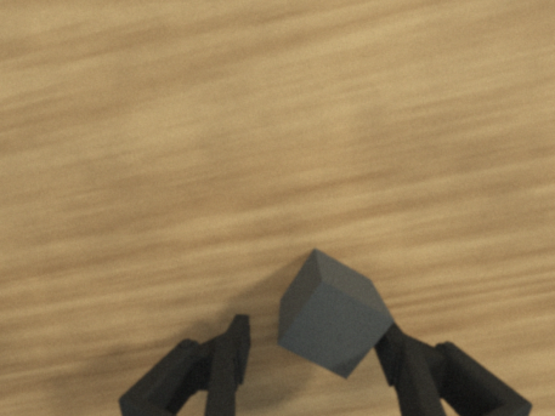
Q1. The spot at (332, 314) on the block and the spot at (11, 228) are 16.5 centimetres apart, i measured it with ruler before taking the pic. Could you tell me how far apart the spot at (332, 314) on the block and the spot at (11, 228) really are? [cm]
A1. 16.5

